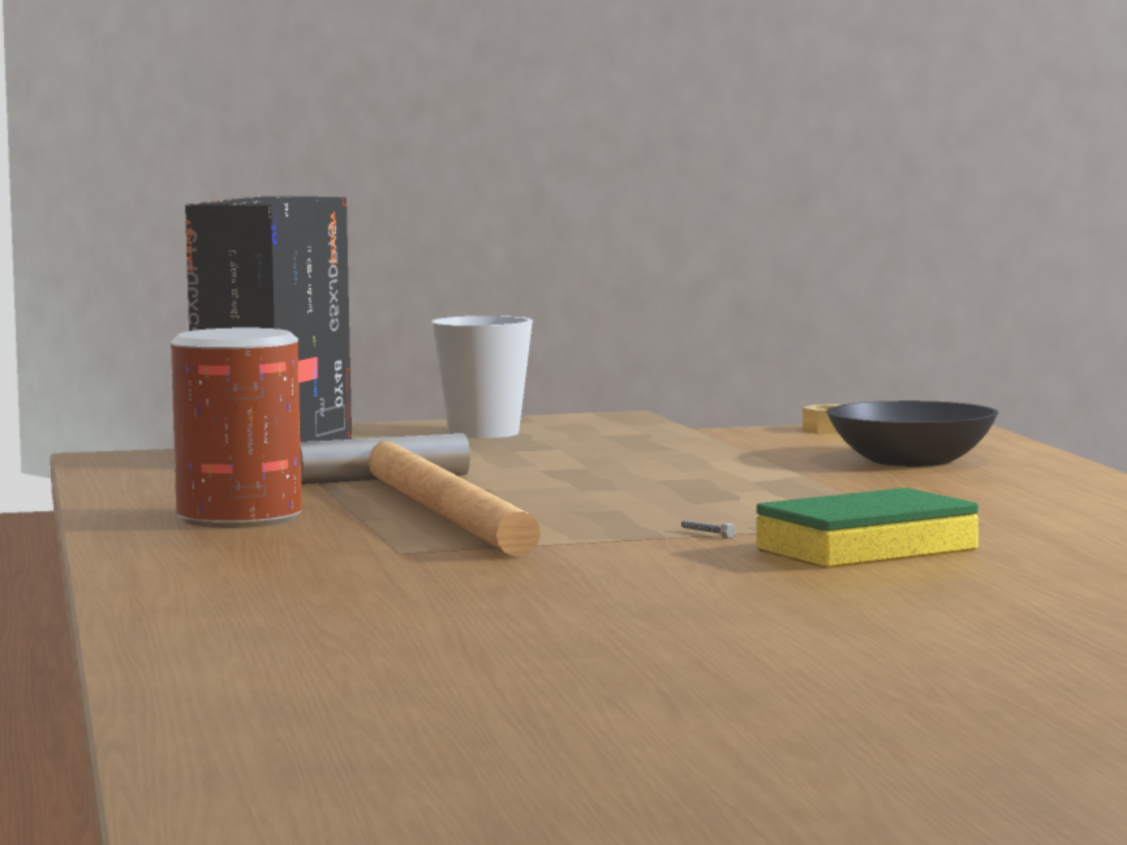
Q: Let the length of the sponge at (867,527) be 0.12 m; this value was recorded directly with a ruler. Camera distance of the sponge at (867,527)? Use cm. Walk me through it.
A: Actual span ≈ 12.0 cm (given)
Edge pixels: (756, 539), (977, 515)
Apparent span = √((977 - 756)² + (539 - 515)²) = 222 px
Focal length ≈ 2730 px
Depth = focal length × actual span / apparent span = 2730 × 12.0 / 222 = 147.6 cm
